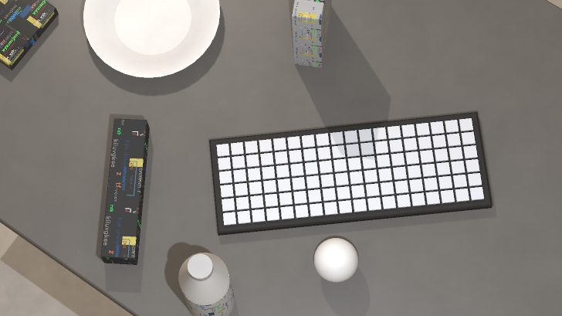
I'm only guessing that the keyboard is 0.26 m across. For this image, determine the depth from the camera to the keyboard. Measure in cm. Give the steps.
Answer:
Actual span ≈ 13.0 cm
Edges: (345, 126), (355, 221)
Span in the image = √((355 - 345)² + (221 - 126)²) = 96 px
Focal length ≈ 1500 px
Distance from the camera = focal length · actual span / span in the image = 1500 · 13.0 / 96 = 203.1 cm
